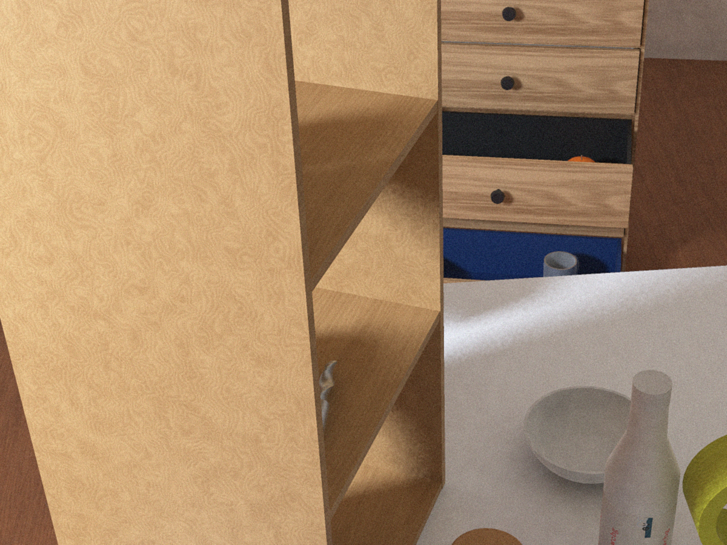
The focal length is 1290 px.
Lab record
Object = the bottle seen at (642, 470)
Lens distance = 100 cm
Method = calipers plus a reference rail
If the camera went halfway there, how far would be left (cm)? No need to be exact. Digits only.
50

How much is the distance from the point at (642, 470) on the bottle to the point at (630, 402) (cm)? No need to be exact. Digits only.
25

